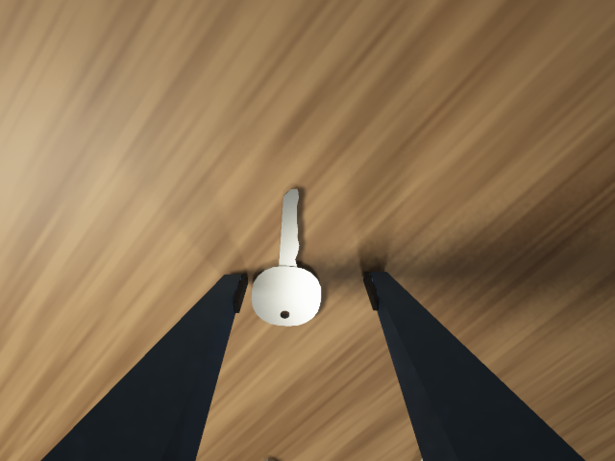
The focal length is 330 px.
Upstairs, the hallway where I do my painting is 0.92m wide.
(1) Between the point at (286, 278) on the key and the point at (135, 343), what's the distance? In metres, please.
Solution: around 0.074m
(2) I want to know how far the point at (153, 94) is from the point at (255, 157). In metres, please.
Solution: around 0.038m
